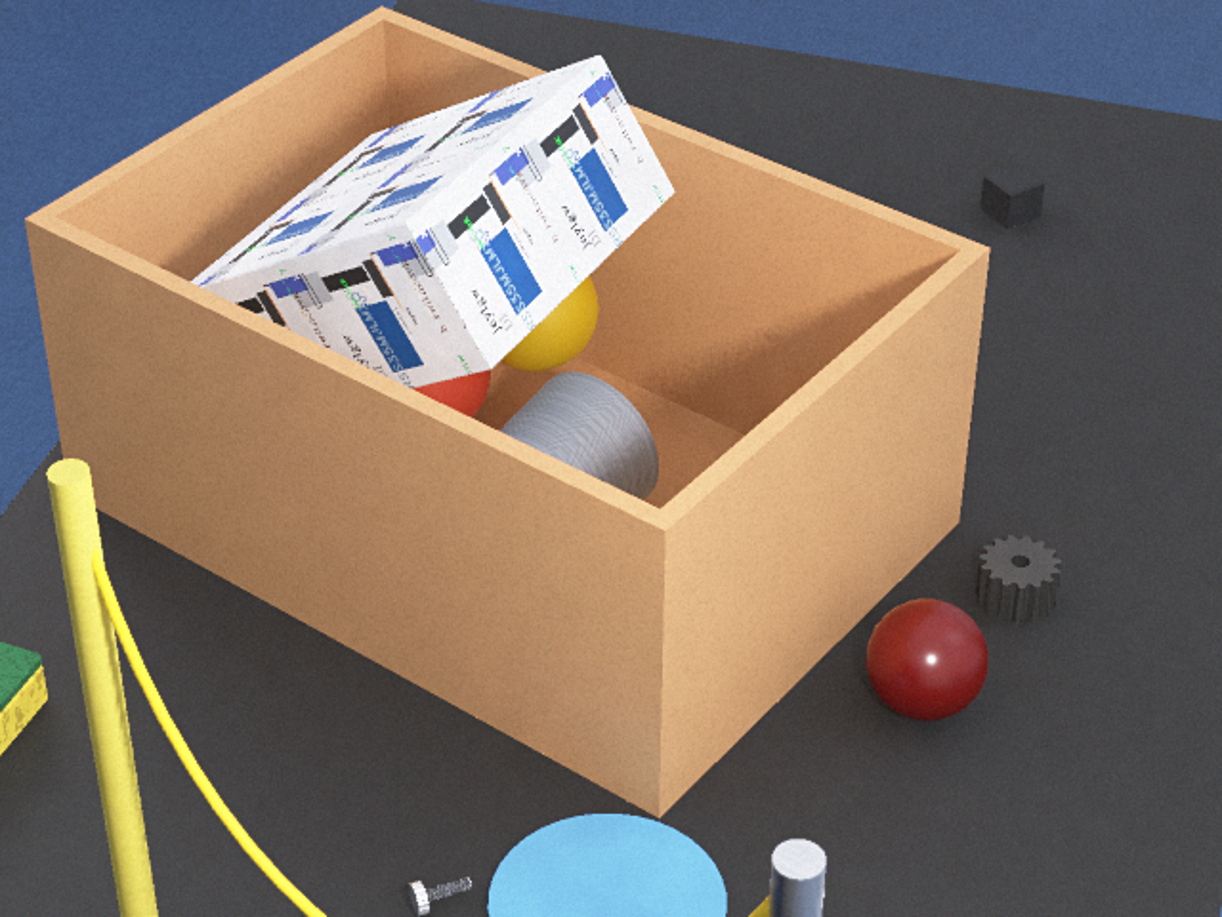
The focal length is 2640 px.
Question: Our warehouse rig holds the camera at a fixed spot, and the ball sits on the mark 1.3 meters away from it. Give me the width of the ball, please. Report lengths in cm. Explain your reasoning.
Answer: Distance from the camera = 130.0 cm (given)
Edges: (867, 659), (988, 659)
Size in pixels = 988 - 867 = 121 px
True size = distance from the camera · size in pixels / focal length = 130.0 · 121 / 2640 = 6.0 cm
